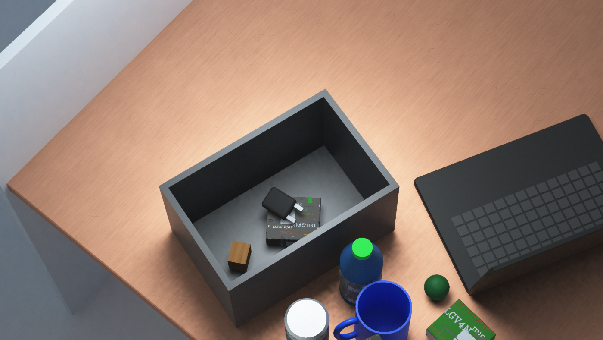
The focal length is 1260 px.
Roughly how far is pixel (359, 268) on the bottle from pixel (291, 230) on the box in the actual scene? 0.18 m.
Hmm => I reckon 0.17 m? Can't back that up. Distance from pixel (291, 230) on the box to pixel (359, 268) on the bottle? 0.18 m.
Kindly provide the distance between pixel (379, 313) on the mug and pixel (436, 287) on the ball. 0.1 m.
